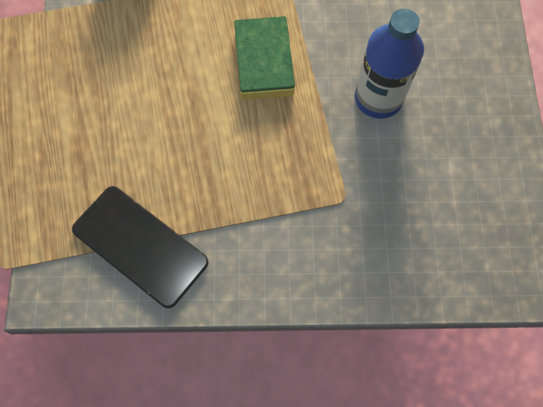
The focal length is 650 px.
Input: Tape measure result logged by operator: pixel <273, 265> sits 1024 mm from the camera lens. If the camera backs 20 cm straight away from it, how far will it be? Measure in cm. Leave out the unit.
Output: 122.4
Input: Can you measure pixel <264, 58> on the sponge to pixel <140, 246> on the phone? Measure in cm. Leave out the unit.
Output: 38.2
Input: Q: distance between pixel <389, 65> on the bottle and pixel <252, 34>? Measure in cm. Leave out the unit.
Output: 27.6
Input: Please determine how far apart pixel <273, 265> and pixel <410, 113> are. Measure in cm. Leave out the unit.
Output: 35.9
